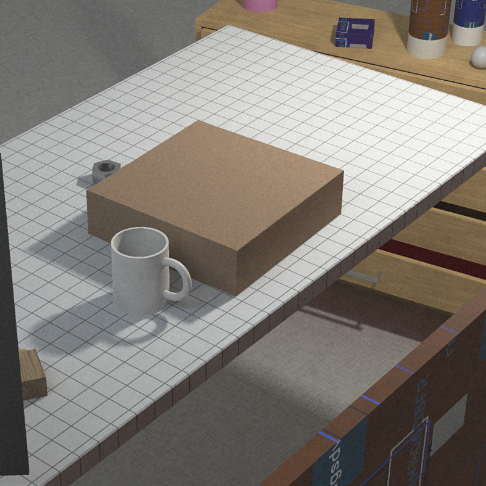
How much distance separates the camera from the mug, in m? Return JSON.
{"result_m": 1.62}
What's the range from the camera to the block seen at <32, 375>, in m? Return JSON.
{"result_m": 1.52}
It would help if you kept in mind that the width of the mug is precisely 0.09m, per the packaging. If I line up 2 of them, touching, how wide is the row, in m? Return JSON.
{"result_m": 0.18}
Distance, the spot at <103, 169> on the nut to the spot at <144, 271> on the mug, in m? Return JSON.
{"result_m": 0.35}
